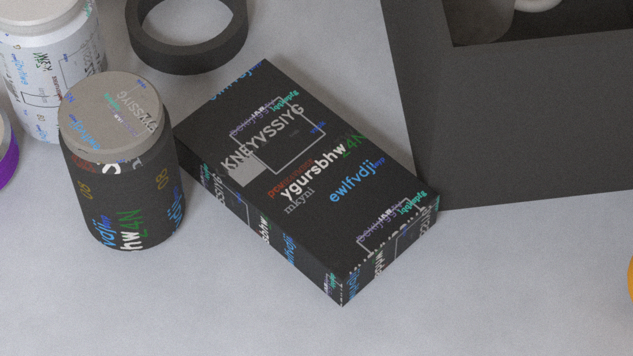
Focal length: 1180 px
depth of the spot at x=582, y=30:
93 cm
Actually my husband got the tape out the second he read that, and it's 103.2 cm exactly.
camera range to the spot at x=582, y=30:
103.2 cm
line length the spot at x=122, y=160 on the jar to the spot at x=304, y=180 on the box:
15.3 cm
